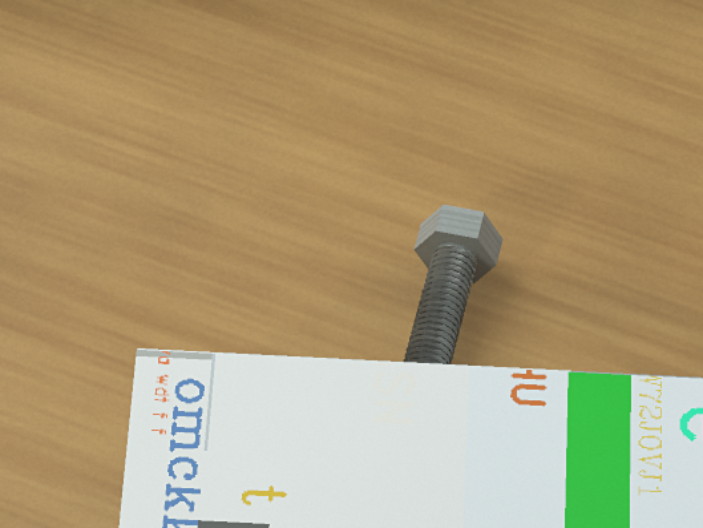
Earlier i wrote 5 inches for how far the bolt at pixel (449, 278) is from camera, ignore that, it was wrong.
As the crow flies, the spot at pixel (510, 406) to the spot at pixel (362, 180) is 3 inches.
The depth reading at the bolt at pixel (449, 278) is 29 inches.
